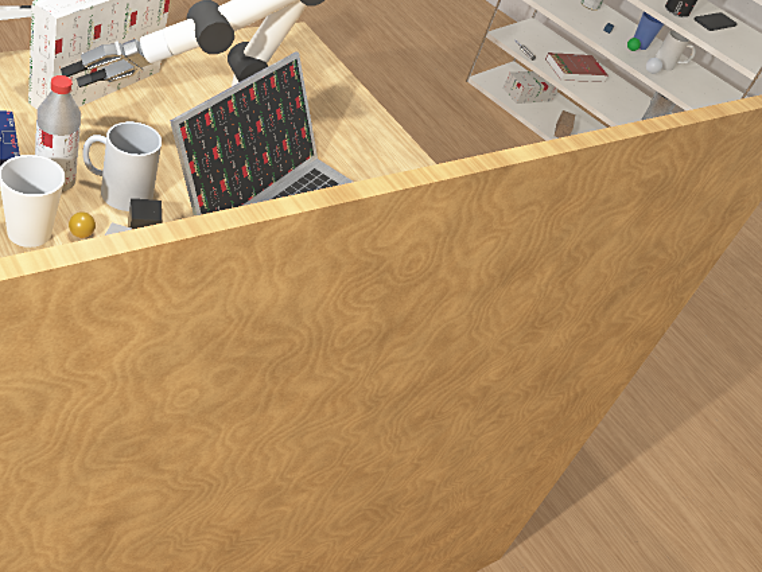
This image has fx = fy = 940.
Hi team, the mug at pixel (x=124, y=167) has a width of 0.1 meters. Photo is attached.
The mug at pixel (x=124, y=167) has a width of 0.1 meters.
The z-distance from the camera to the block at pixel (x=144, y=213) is 1.4 meters.
